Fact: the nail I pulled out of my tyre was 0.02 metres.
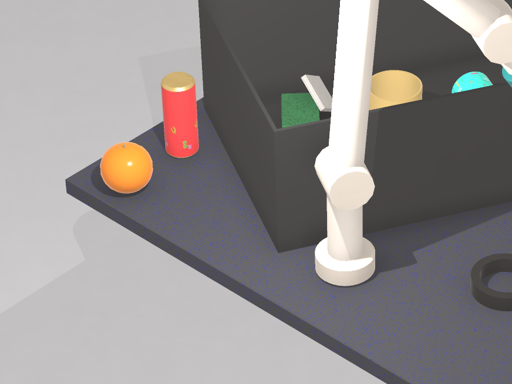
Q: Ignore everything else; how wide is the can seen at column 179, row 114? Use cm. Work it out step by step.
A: Distance: about 319.2 cm
Edges: (163, 116), (196, 114)
Size in the image = sqrt((196 - 163)^2 + (116 - 114)^2) = 33 px
Focal length: about 2050 px
Real size = distance * size in the image / focal length = 319.2 * 33 / 2050 = 5.1 cm
